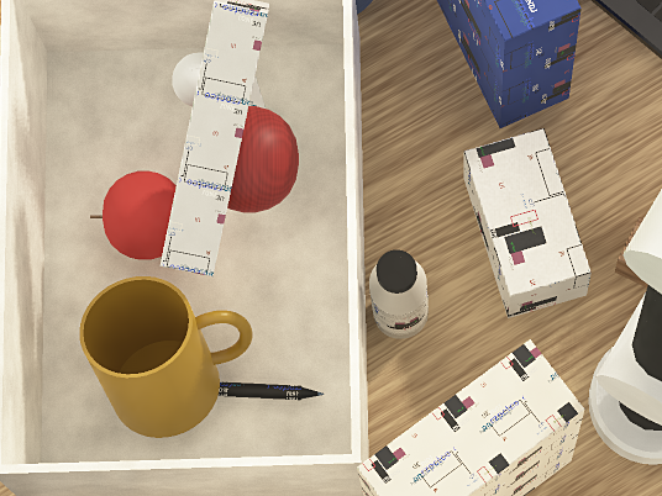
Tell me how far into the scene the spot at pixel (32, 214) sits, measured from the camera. Estimated at 188 cm.
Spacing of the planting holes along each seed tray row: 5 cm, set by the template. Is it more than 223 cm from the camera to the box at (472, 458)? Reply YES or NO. NO
